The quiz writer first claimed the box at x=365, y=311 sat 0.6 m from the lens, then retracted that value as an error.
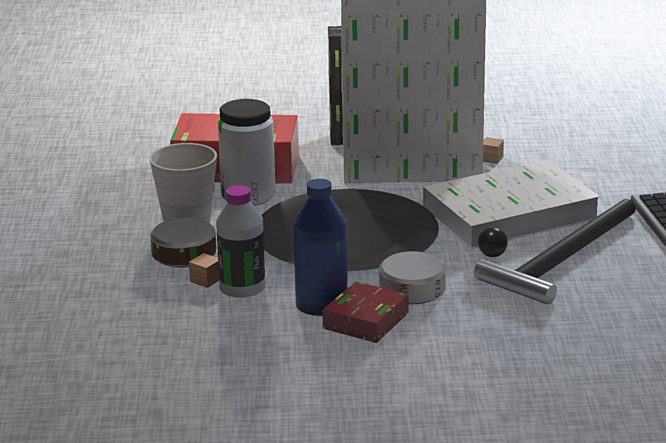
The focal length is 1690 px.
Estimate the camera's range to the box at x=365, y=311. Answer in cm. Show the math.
Actual span ≈ 8.8 cm
Edge pixels: (330, 303), (399, 320)
Span in pixels = √((399 - 330)² + (320 - 303)²) = 71 px
Depth = focal length · actual span / span in pixels = 1690 · 8.8 / 71 = 209.5 cm
